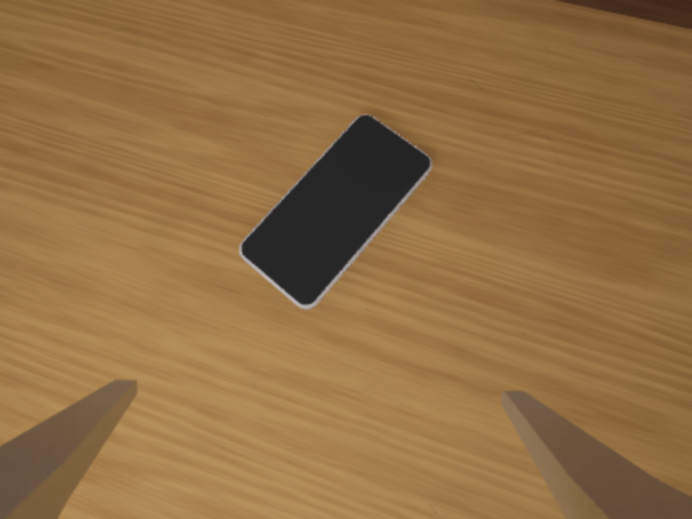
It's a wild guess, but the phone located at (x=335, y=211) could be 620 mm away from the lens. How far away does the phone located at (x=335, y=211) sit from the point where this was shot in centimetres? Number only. 32.6
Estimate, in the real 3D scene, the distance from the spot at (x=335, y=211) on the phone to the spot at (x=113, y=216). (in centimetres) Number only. 17.7
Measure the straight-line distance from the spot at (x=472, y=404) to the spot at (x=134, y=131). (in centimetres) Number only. 33.9
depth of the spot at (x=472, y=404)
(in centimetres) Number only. 29.7
